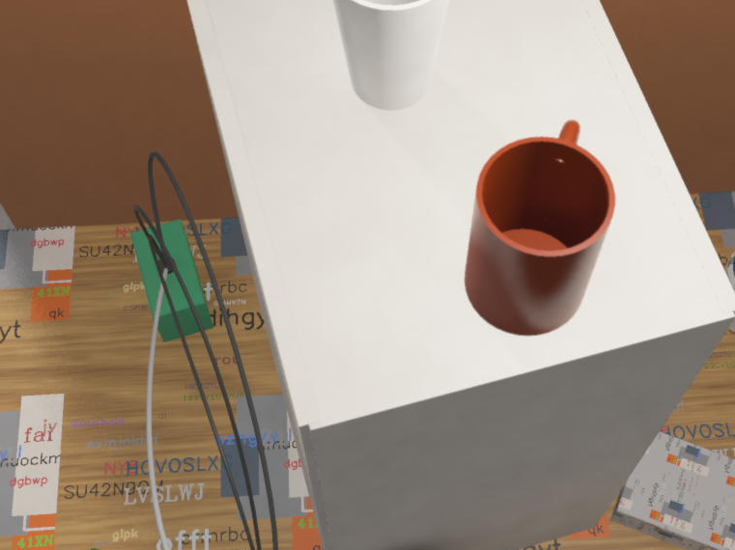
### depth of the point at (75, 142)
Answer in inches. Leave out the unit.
56.7

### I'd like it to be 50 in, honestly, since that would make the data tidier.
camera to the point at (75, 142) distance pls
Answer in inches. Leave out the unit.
56.7

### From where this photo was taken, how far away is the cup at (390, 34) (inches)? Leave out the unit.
24.8

